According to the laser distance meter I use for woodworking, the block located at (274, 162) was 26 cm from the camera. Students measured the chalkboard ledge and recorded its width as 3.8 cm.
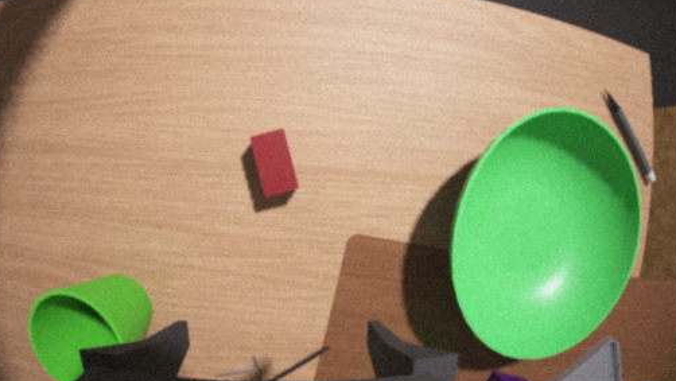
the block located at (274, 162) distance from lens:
26 cm
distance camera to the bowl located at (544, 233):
31.3 cm
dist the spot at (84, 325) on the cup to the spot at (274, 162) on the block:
21.1 cm
